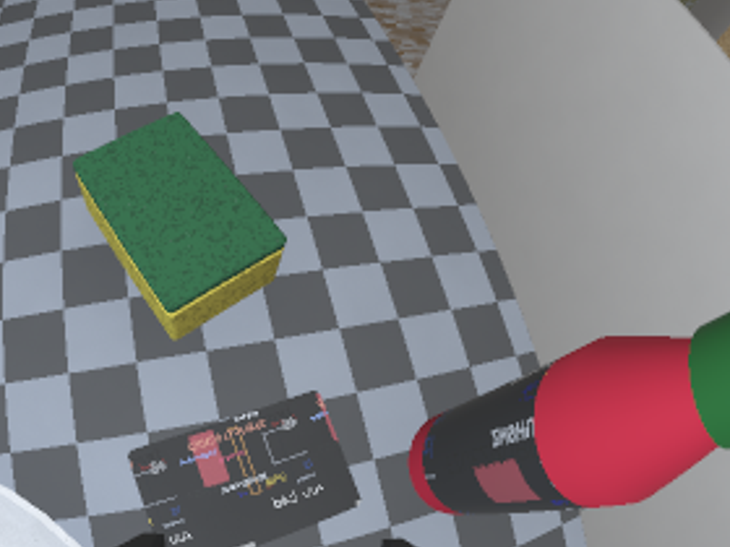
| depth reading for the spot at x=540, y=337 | 72.2 centimetres |
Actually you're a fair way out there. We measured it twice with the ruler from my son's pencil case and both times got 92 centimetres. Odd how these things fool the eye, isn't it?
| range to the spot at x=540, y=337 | 92 centimetres |
